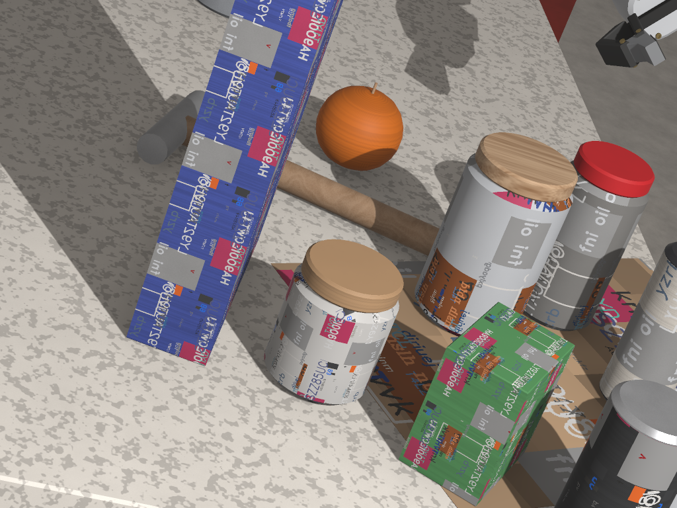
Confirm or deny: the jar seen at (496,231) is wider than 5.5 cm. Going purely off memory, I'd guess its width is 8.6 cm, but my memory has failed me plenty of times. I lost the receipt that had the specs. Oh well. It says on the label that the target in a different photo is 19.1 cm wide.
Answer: yes
